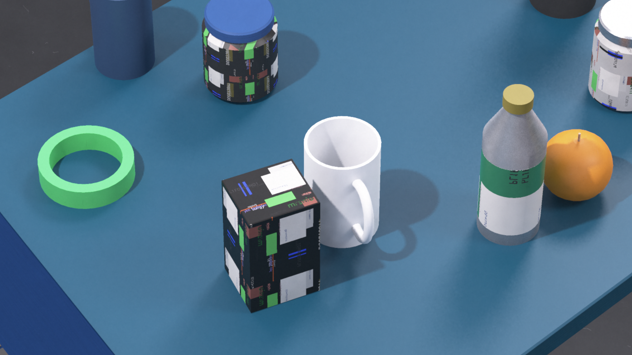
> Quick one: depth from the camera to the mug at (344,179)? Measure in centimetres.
237 cm
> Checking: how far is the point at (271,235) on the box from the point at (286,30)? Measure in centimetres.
43 cm
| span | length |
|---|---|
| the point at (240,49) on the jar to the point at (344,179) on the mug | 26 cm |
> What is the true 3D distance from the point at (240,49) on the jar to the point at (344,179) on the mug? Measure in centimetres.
26 cm
